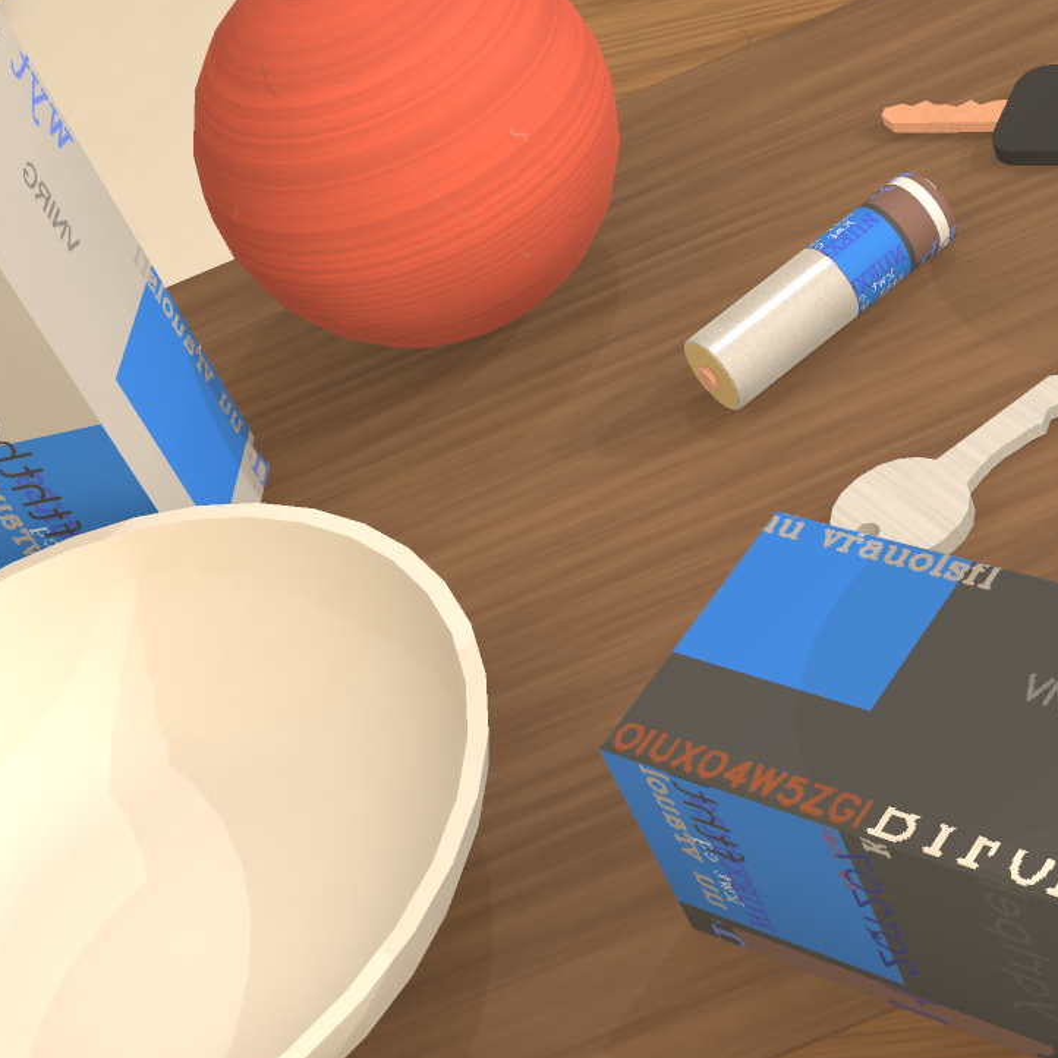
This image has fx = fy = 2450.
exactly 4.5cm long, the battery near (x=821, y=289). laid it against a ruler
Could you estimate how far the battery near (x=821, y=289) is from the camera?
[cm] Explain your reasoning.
Actual span: about 4.5 cm (from the question)
Edges: (701, 383), (941, 195)
Apparent span = sqrt((941 - 701)^2 + (383 - 195)^2) = 305 px
Depth = focal length * actual span / apparent span = 2450 * 4.5 / 305 = 36.1 cm
